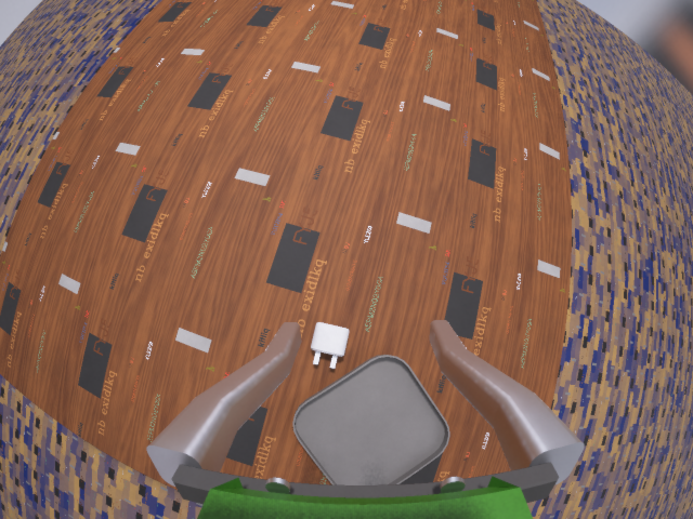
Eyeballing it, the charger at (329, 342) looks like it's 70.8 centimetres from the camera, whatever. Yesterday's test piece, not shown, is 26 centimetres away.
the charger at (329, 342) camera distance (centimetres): 40
